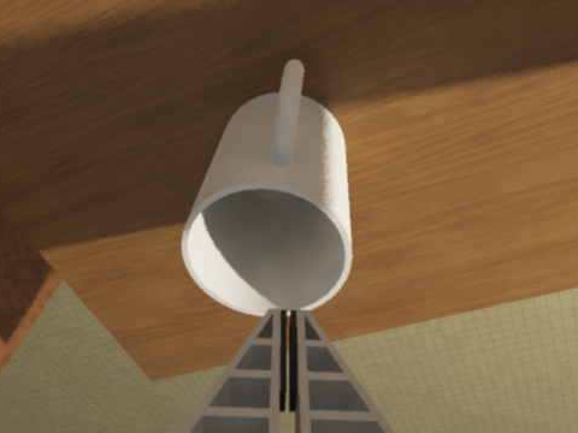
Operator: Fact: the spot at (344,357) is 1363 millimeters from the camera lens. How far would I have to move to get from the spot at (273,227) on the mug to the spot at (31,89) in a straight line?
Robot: approx. 143 millimeters
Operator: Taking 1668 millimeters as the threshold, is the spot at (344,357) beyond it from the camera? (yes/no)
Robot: no
